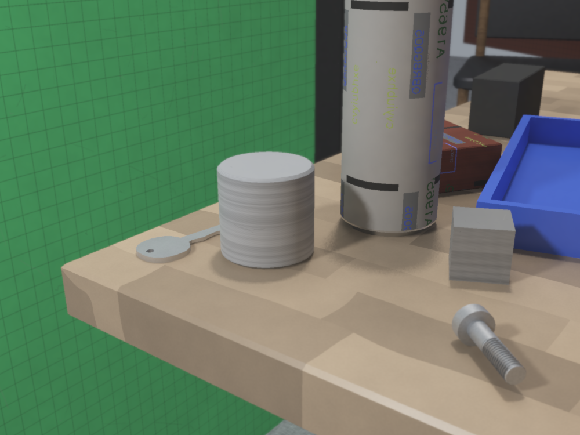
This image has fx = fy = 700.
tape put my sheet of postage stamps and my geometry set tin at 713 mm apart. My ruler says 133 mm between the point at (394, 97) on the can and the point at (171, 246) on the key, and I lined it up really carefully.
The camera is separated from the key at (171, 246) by 353 mm.
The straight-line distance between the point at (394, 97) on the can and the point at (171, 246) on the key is 133 mm.
